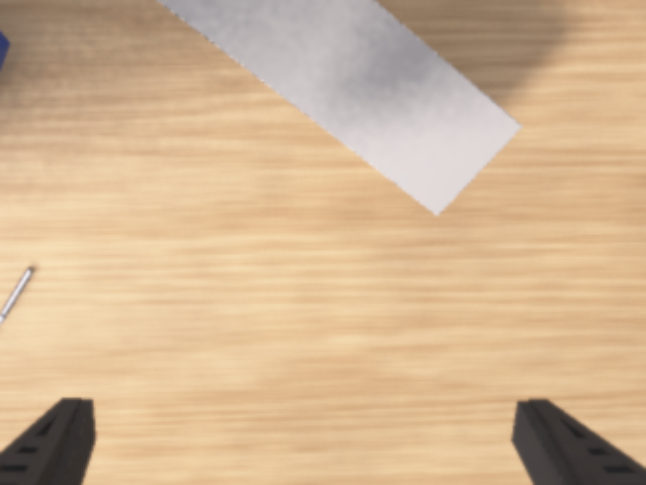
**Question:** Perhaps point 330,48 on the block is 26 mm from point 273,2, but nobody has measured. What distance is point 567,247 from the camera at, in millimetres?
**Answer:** 299 mm

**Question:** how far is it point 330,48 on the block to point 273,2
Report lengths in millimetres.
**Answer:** 21 mm

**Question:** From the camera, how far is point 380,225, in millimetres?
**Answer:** 285 mm

